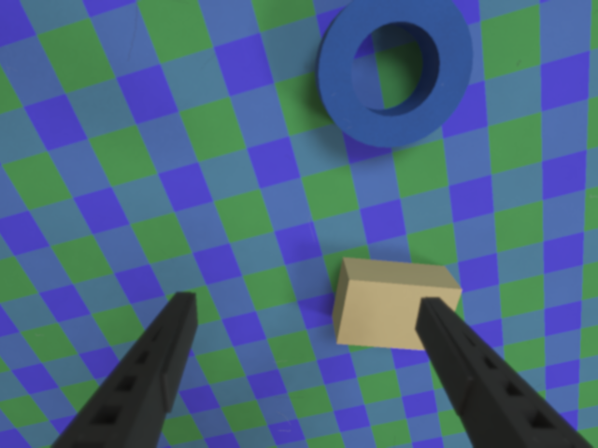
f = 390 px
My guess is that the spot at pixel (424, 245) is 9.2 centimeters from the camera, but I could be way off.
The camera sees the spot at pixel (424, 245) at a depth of 19.2 centimeters.
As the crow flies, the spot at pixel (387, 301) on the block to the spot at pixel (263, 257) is 6.3 centimeters.
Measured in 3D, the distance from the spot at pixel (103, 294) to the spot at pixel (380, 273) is 14 centimeters.
